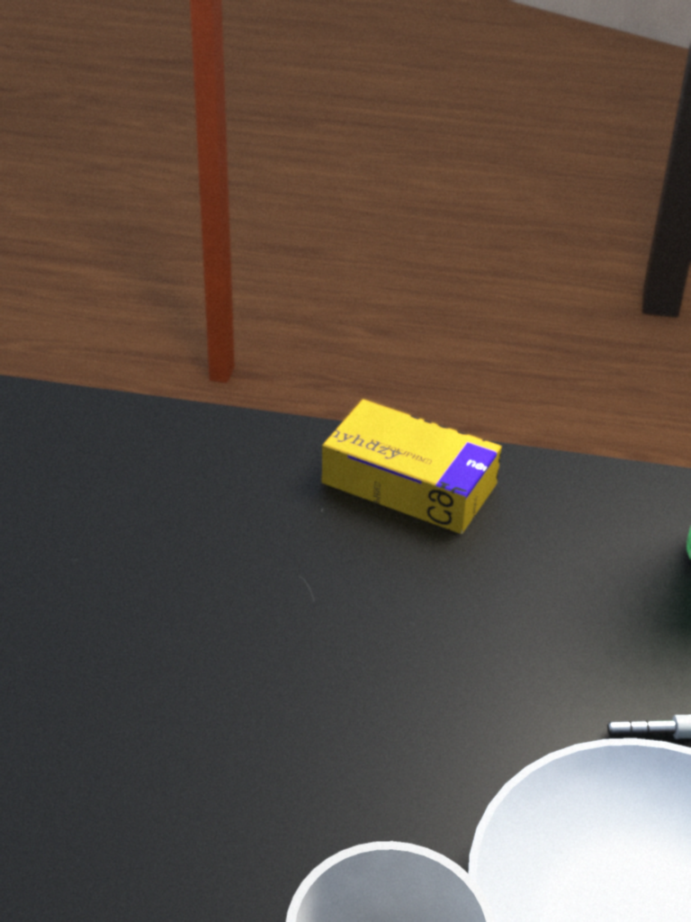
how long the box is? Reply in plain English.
It's 89 millimeters long.
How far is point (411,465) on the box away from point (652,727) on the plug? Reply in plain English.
Around 185 millimeters.
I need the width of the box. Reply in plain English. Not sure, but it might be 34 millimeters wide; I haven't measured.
That'd be about 52 millimeters.
